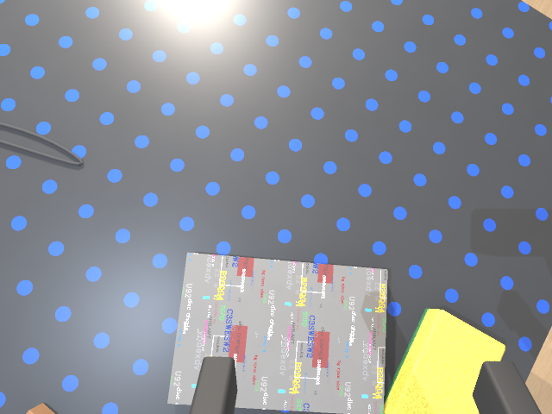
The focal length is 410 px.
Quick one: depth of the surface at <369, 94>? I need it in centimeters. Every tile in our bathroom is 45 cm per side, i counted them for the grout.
42 cm.
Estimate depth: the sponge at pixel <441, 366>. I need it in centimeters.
33.8 cm.
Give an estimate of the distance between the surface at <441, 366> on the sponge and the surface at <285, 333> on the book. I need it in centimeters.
13.3 cm.
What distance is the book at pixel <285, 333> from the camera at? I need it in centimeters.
35.2 cm.
